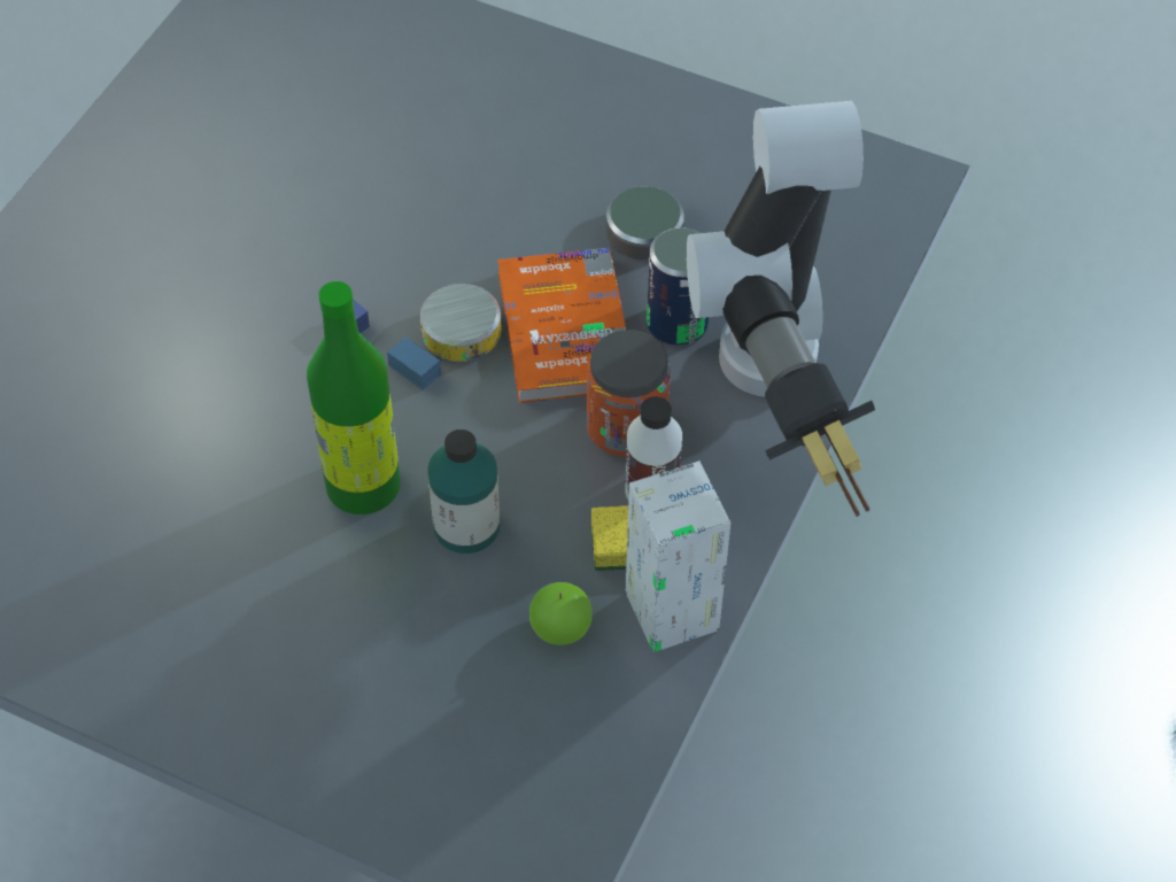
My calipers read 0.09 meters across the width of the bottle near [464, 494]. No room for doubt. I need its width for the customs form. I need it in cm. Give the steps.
Physical size = 9.0 cm, as given
No estimate is needed, so the answer is 9.0 cm.
